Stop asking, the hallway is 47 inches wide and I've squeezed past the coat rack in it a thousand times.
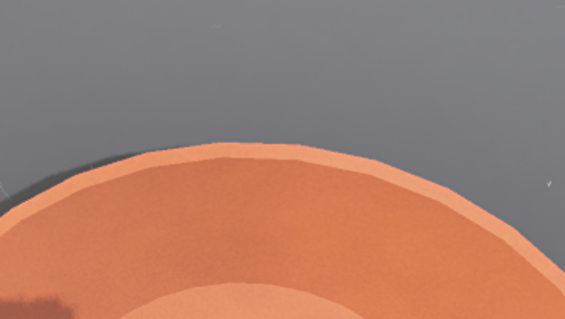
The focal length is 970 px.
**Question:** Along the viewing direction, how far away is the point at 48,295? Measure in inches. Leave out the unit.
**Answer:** 8.2

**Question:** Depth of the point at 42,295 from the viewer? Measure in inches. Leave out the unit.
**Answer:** 8.2

